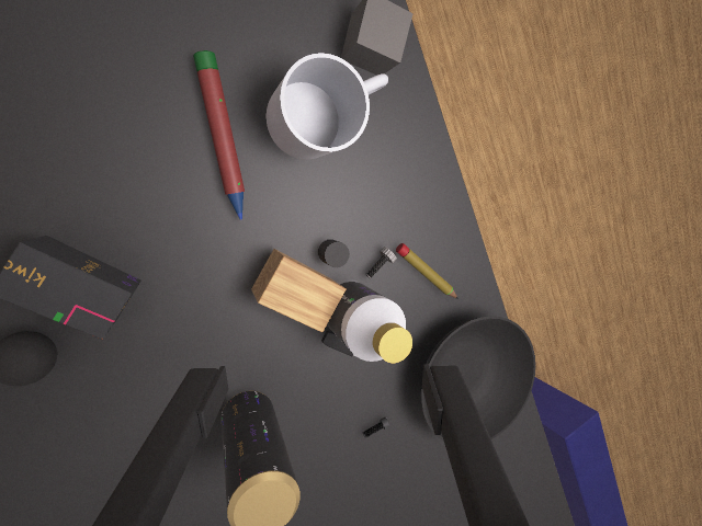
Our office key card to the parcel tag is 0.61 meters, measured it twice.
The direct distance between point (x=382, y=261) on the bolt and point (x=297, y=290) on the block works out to 0.11 meters.
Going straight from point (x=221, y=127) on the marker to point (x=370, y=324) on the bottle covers 0.21 meters.
